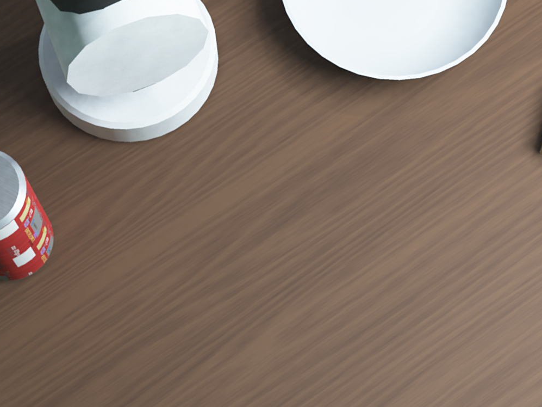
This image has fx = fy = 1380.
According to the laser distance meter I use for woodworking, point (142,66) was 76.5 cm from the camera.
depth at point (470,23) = 84.6 cm
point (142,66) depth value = 76.5 cm
